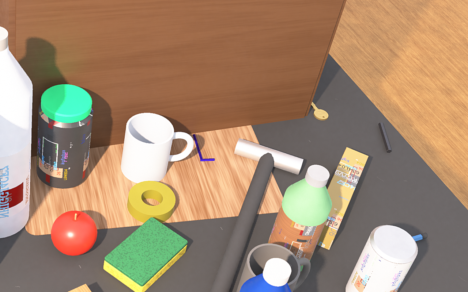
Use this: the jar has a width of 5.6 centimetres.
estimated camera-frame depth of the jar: 83.6 centimetres
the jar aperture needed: 5.6 centimetres
